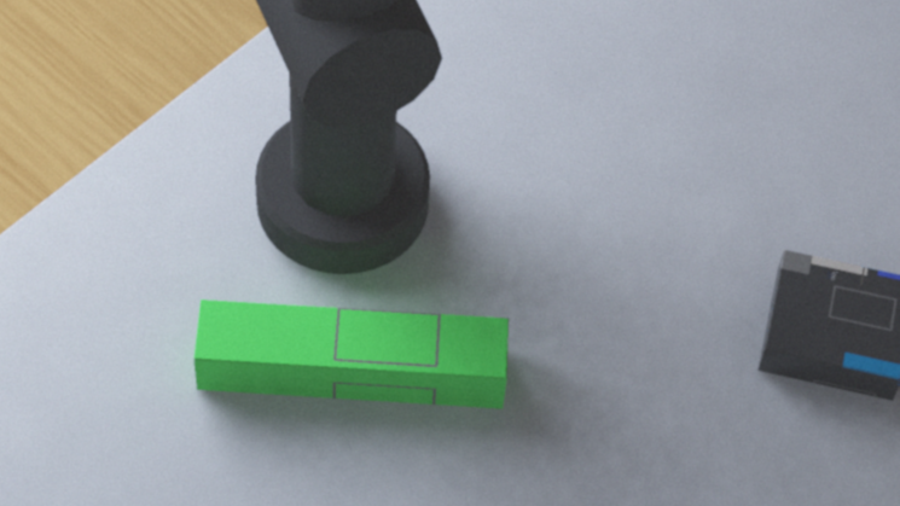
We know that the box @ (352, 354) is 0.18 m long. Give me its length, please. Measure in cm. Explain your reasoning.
Physical size = 18.0 cm (your figure)
There's nothing to calculate: the length is 18.0 cm.
